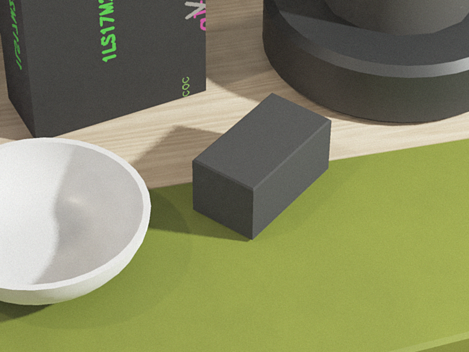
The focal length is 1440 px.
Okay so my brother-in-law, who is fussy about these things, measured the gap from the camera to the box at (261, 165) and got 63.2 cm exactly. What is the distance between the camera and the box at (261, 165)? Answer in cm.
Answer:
63.2 cm
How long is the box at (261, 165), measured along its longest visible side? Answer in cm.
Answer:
6.9 cm
